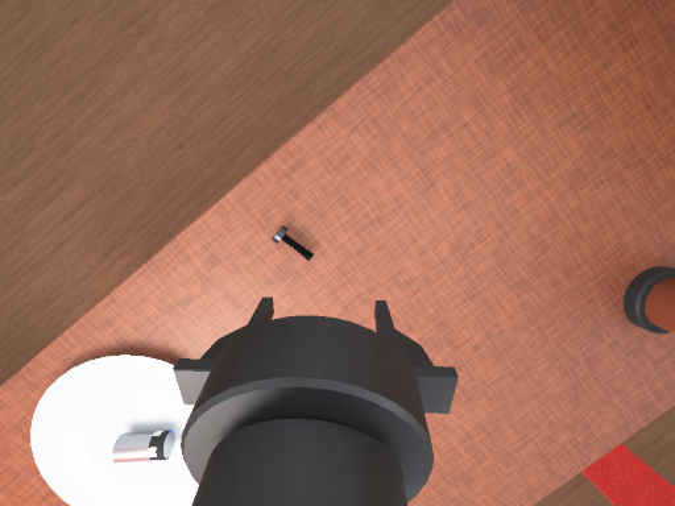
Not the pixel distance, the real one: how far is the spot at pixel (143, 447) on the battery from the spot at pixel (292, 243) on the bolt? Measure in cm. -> It's about 31.6 centimeters.
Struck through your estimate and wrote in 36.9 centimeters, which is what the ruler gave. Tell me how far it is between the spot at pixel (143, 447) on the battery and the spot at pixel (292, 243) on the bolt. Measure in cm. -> I get 36.9 centimeters.
